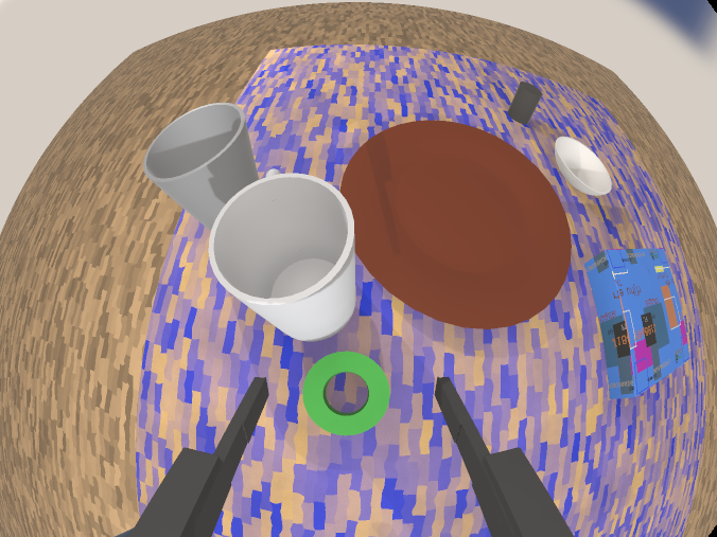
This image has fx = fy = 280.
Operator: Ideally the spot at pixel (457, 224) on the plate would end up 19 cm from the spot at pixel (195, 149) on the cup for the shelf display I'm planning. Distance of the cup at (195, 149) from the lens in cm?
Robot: 20.1
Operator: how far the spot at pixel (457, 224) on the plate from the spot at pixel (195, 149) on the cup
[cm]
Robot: 25
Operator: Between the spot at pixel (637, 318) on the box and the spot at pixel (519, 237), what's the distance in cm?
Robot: 16
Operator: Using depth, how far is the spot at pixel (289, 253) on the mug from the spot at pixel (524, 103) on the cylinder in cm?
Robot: 37.5
